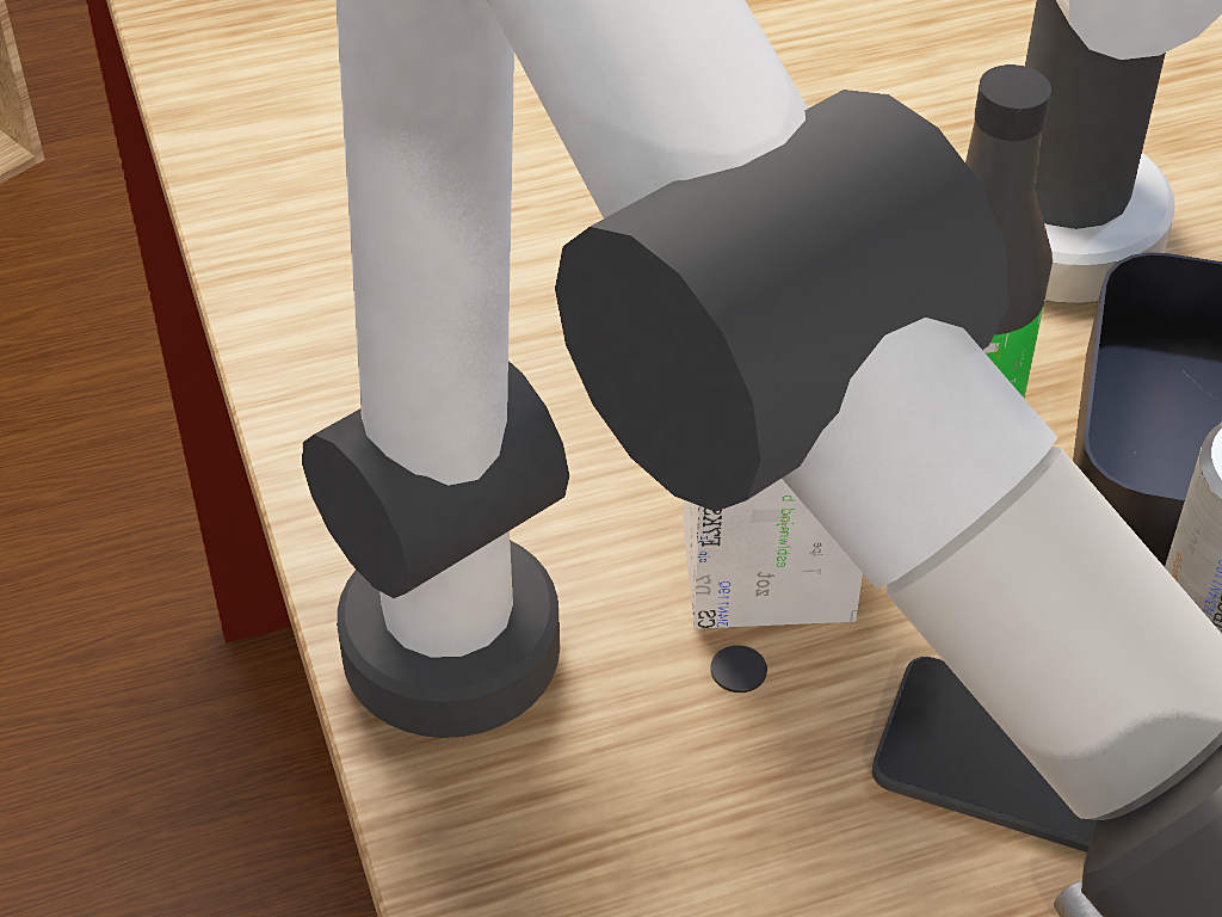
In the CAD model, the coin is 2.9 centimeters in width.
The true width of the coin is 2.9 centimeters.
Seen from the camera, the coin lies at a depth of 109.4 centimeters.
